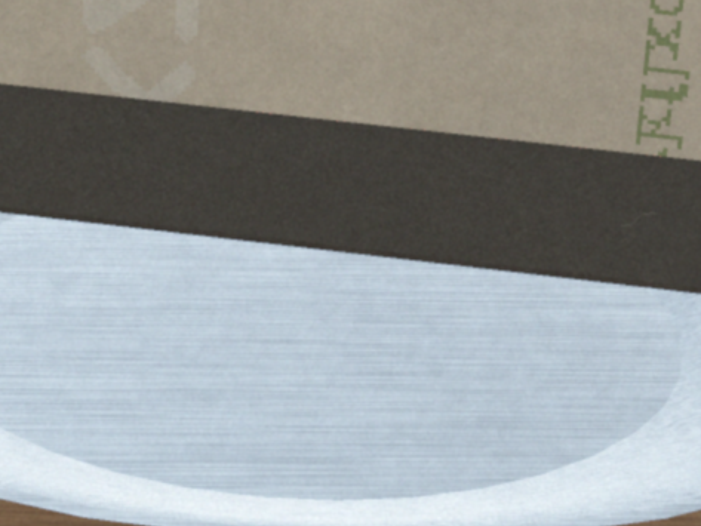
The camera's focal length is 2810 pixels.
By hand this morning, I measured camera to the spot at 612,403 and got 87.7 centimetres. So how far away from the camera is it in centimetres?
87.7 centimeters
